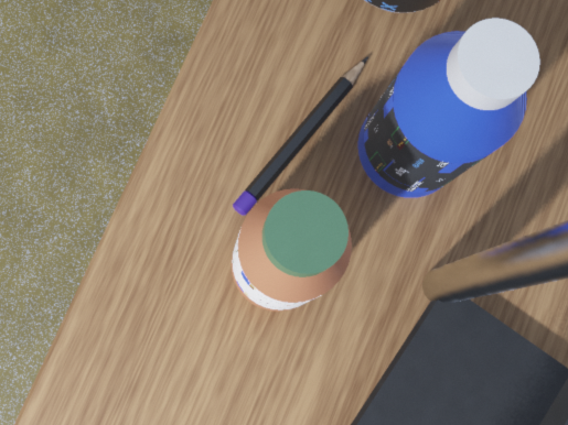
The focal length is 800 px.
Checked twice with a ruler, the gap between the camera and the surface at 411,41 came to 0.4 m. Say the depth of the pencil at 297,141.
0.377 m
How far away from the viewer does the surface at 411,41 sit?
0.4 m
